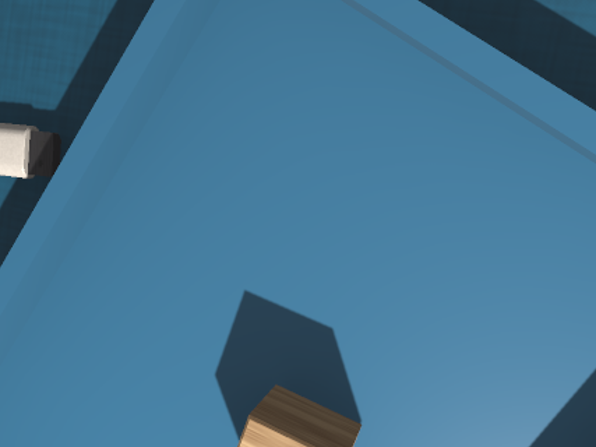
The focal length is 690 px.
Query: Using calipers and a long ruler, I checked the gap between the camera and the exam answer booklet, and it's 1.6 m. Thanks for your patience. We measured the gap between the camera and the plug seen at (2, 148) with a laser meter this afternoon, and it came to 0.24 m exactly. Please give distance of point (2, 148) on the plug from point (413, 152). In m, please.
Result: approximately 0.144 m
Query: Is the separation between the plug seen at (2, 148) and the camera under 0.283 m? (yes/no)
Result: yes
